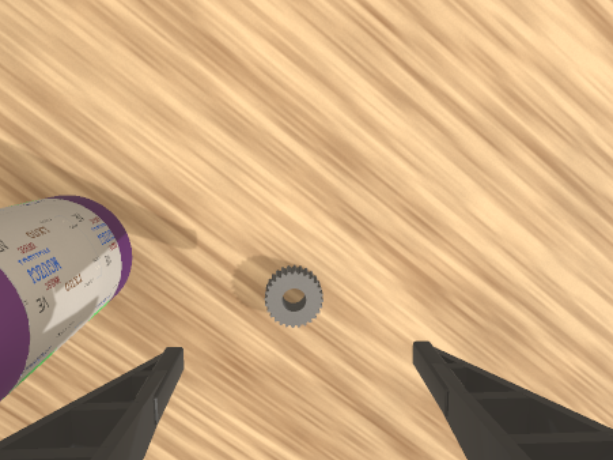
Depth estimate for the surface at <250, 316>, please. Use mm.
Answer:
224
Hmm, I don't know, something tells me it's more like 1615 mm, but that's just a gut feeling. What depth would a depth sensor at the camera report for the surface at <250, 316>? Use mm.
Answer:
224
